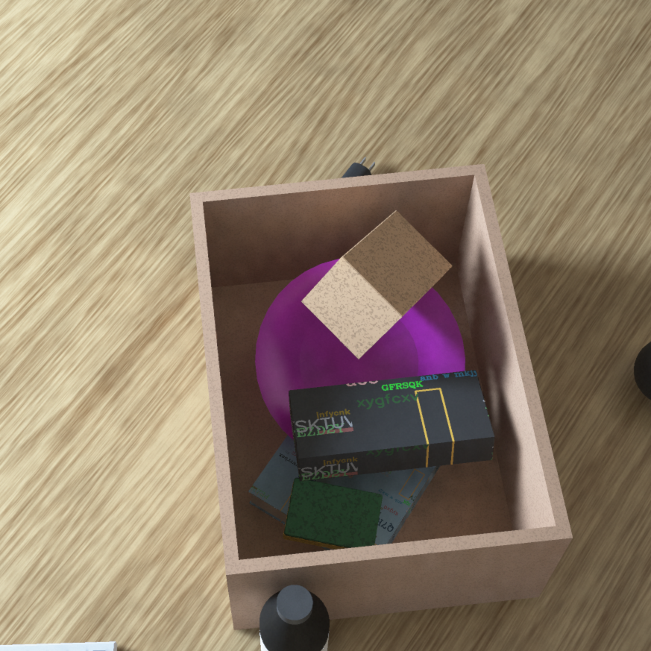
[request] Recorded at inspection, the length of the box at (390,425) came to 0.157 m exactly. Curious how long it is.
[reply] 0.157 m
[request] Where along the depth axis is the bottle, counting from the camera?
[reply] Approx. 0.888 m
